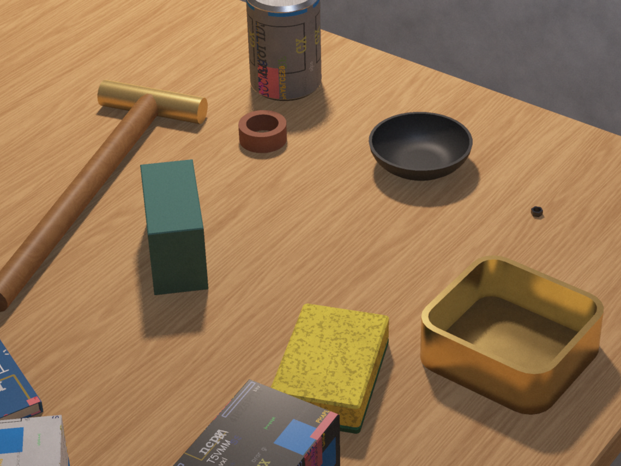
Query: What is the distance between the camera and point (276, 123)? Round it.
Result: 1.5 metres
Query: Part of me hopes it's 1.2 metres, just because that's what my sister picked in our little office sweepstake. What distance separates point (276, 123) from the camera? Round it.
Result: 1.5 metres
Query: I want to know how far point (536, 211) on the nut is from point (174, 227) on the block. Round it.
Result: 0.3 metres
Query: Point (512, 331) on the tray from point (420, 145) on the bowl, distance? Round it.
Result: 0.3 metres
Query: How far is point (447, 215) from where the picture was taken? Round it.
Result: 1.4 metres
